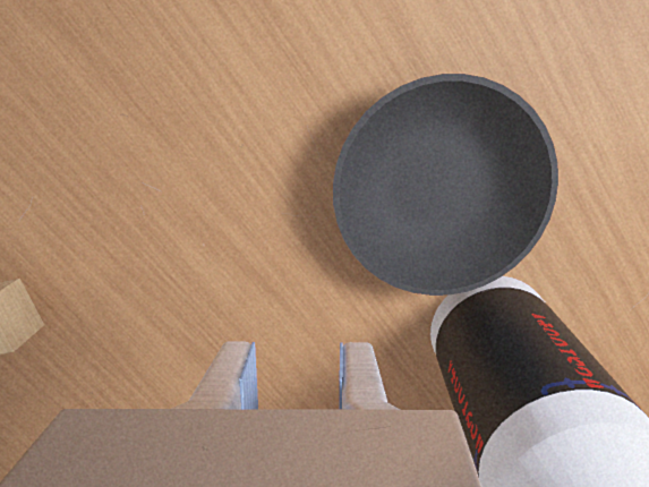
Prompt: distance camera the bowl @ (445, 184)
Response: 244 millimeters

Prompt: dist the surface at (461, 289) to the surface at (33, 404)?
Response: 258 millimeters

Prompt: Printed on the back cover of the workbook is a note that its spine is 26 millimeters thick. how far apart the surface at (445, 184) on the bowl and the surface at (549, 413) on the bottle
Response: 122 millimeters

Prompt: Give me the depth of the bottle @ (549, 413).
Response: 162 millimeters

